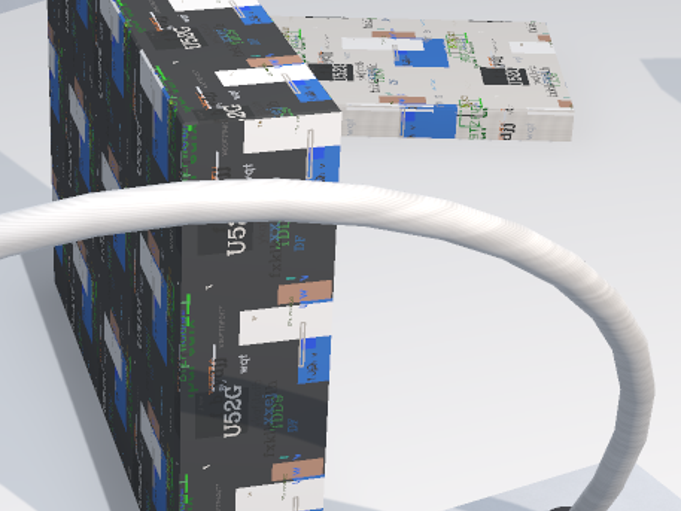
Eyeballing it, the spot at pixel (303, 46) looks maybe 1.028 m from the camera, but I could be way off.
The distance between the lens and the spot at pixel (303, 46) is 1.185 m.
